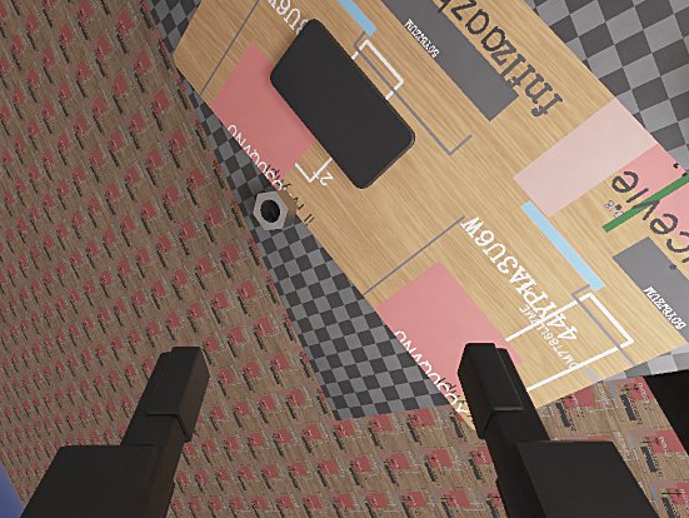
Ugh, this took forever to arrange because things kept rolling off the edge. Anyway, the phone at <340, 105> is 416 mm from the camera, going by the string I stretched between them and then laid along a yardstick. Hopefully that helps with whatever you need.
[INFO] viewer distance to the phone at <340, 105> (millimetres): 416
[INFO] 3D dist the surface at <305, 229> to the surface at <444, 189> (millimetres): 178
